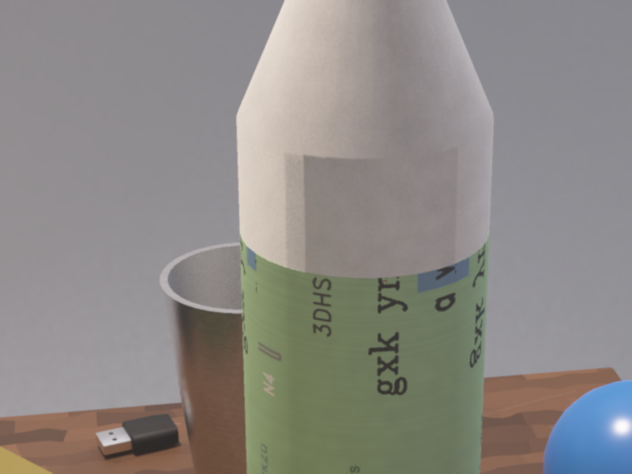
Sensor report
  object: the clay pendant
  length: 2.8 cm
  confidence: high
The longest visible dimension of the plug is 3.3 cm.
